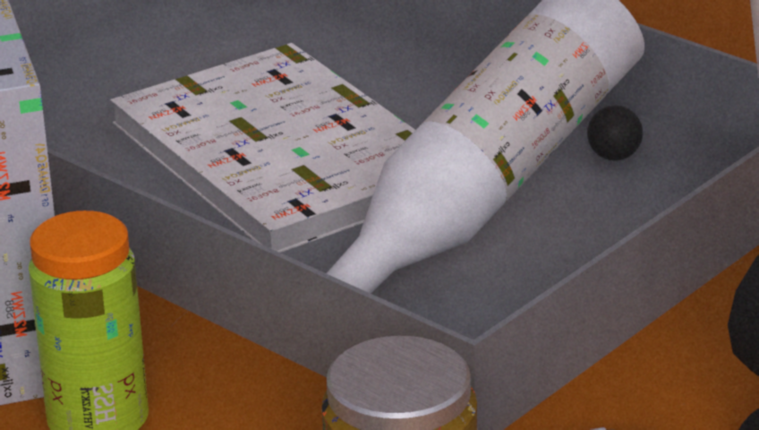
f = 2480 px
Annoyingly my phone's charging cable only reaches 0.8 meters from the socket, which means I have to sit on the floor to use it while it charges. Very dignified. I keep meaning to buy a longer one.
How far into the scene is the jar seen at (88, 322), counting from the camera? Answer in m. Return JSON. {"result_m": 1.45}
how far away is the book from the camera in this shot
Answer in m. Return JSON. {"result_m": 1.77}
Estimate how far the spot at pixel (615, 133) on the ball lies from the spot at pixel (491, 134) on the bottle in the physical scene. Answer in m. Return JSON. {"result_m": 0.17}
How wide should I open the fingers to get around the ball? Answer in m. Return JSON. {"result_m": 0.04}
